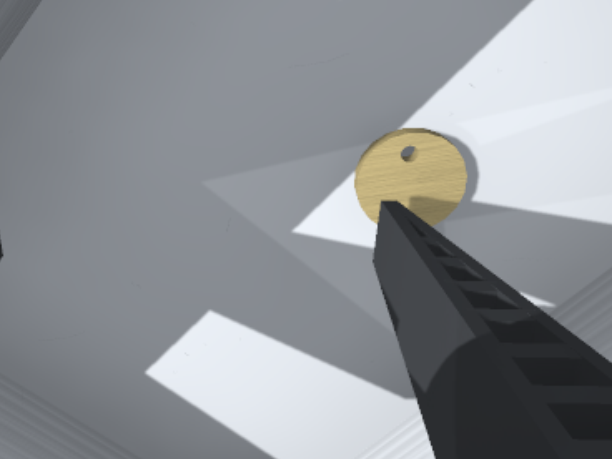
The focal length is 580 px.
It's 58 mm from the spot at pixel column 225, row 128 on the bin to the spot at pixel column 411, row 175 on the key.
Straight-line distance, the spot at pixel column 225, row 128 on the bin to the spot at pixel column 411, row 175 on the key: 58 mm.
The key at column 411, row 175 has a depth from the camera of 178 mm.
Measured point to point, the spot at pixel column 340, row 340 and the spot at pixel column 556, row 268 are 76 mm apart.
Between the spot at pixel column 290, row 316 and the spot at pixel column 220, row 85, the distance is 86 mm.
